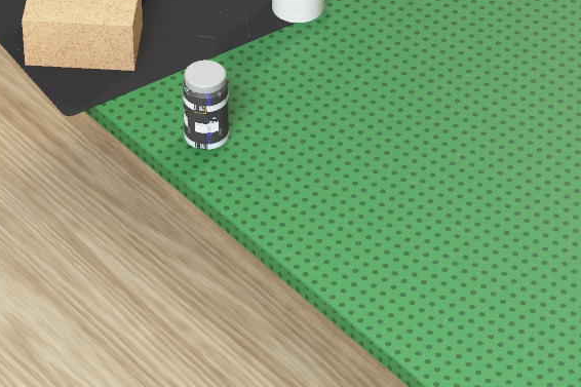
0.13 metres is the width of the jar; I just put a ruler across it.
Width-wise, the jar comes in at 0.13 metres.
